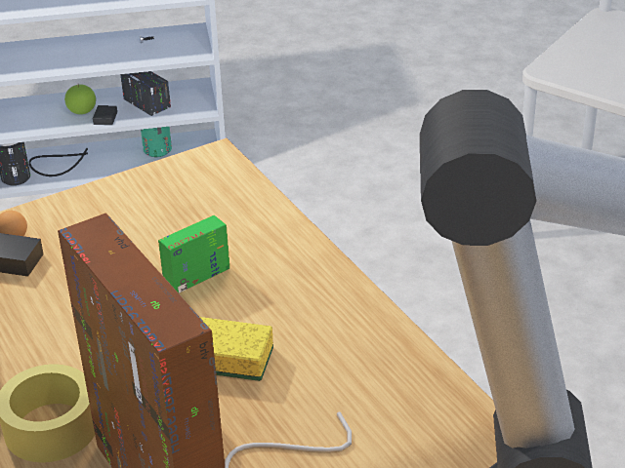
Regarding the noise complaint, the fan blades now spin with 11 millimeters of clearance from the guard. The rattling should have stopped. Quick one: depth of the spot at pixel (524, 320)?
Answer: The camera is separated from the spot at pixel (524, 320) by 1059 millimeters.
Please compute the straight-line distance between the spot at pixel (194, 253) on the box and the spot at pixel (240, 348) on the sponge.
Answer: The direct distance between the spot at pixel (194, 253) on the box and the spot at pixel (240, 348) on the sponge works out to 174 millimeters.
